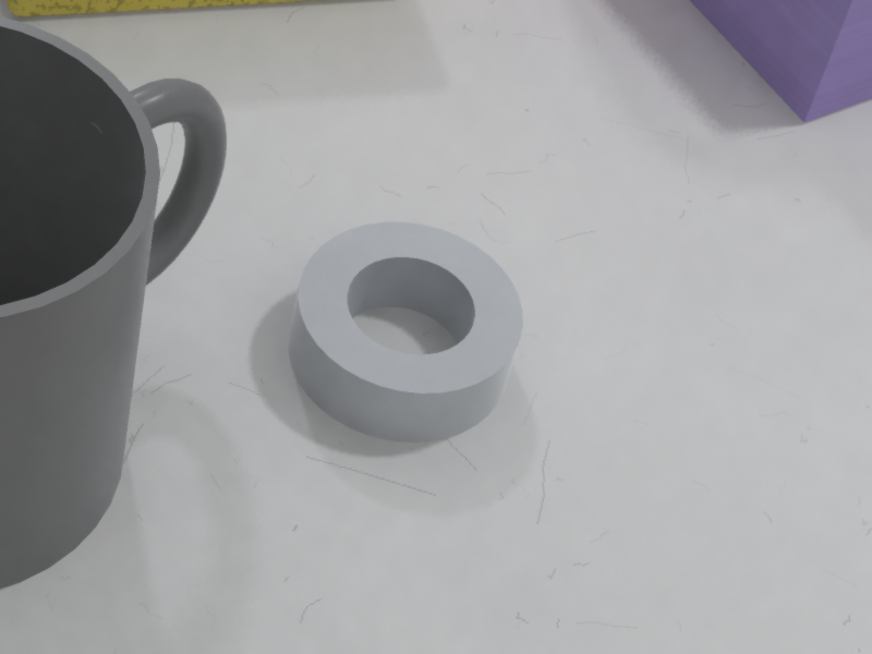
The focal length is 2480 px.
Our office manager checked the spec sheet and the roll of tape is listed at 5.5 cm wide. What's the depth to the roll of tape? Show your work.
Actual size = 5.5 cm (from the question)
Edge pixels: (296, 305), (513, 359)
Apparent size = √((513 − 296)² + (359 − 305)²) = 224 px
Depth = focal length × actual size ÷ apparent size = 2480 × 5.5 ÷ 224 = 60.9 cm
